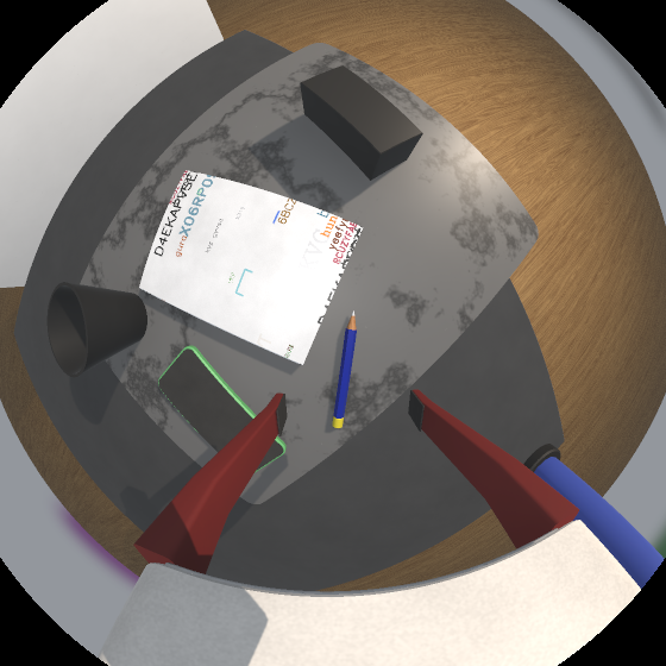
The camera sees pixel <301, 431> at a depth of 0.25 m.
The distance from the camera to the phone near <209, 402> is 0.236 m.
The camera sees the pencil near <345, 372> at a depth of 0.23 m.
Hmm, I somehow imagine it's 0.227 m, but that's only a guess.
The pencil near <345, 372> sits 0.23 m from the camera.
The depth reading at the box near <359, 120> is 0.153 m.
